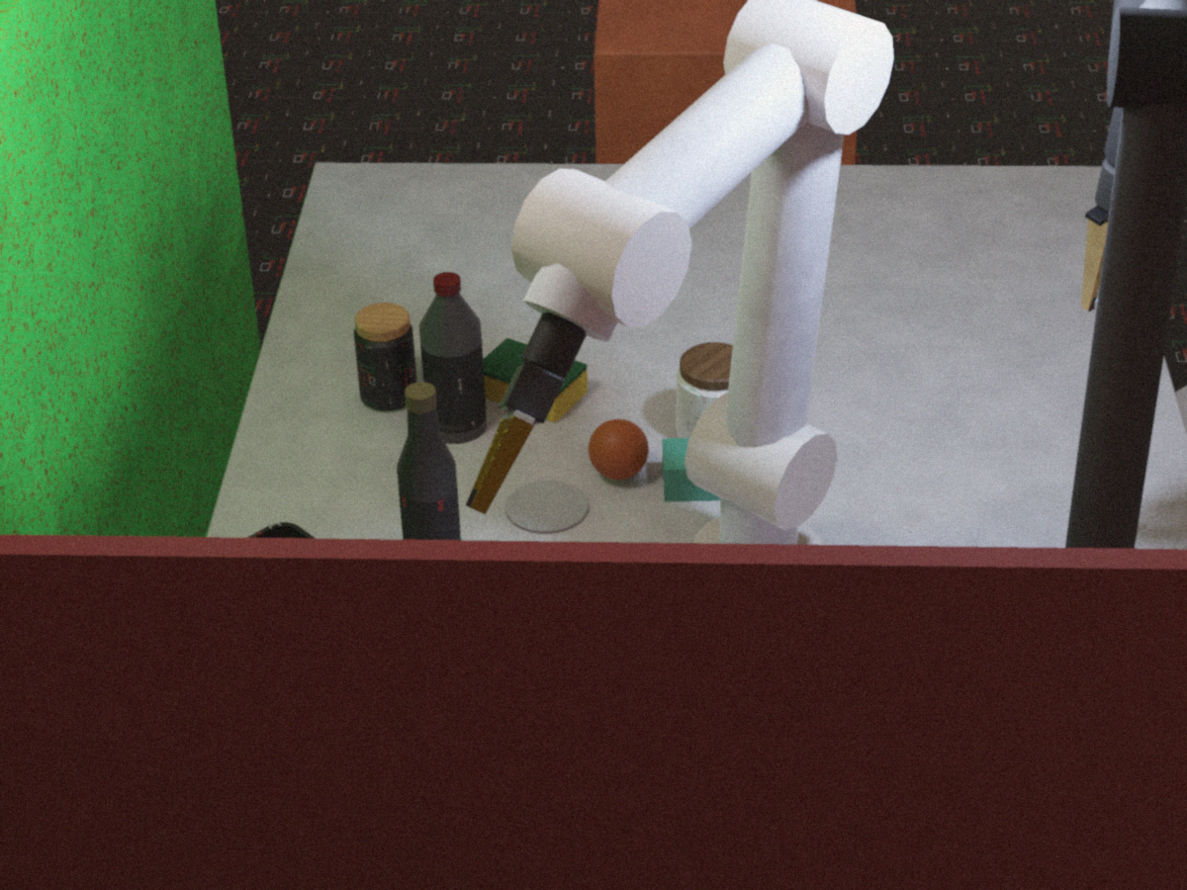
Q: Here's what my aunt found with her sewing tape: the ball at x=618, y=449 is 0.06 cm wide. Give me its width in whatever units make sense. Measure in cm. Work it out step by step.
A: 0.06 cm can't be right, so I'll go by the picture.
Depth ≈ 238.8 cm
Edge pixels: (589, 449), (648, 449)
Apparent size = 648 - 589 = 59 px
Focal length ≈ 2200 px
Real size = depth · apparent size / focal length = 238.8 · 59 / 2200 = 6.4 cm
